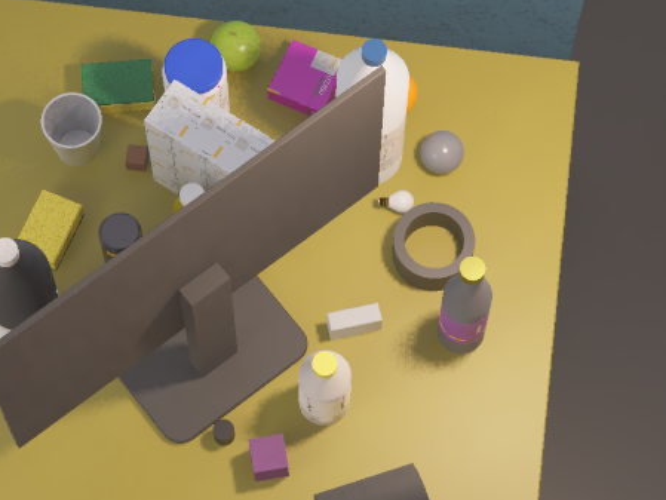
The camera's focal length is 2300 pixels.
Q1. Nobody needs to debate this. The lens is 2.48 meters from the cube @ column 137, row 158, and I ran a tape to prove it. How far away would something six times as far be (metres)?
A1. 14.88 meters.

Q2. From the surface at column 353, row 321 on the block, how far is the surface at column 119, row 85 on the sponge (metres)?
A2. 0.37 meters.

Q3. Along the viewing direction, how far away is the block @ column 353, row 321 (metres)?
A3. 2.4 meters.

